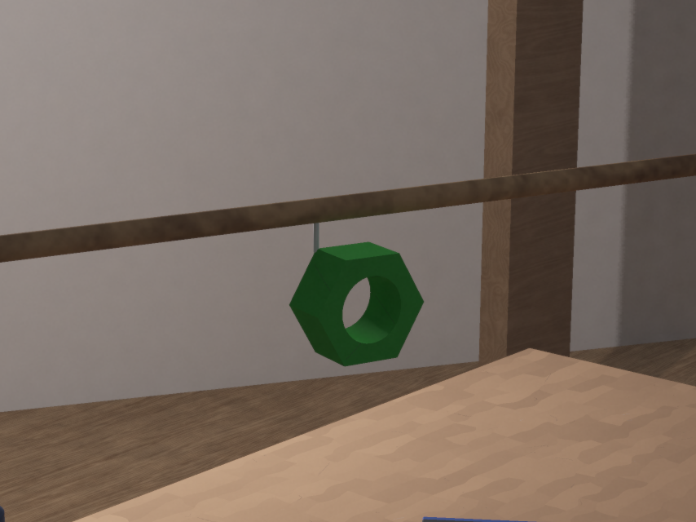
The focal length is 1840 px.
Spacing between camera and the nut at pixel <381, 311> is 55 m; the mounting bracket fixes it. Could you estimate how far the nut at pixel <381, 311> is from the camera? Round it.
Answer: It looks closer to 55 centimetres, so I'd double-check that 55 m.
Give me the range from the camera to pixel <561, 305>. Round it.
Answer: Depth: 332 centimetres.
